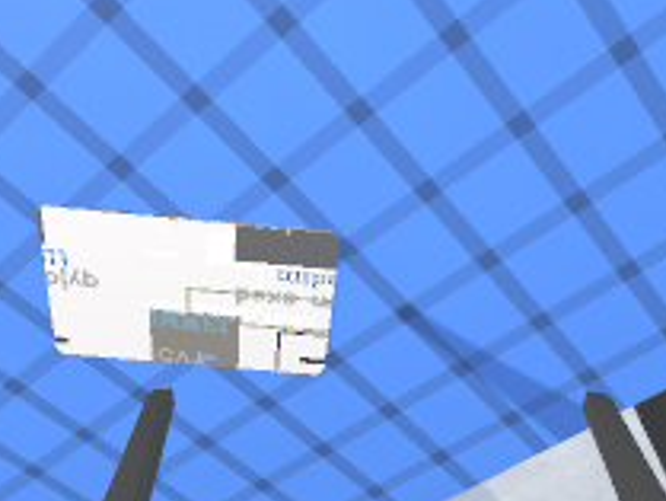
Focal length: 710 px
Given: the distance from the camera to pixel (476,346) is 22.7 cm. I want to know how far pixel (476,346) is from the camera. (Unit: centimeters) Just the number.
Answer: 22.7
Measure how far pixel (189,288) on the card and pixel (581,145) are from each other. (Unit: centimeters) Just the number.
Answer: 11.8
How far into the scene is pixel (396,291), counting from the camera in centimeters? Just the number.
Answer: 21.6
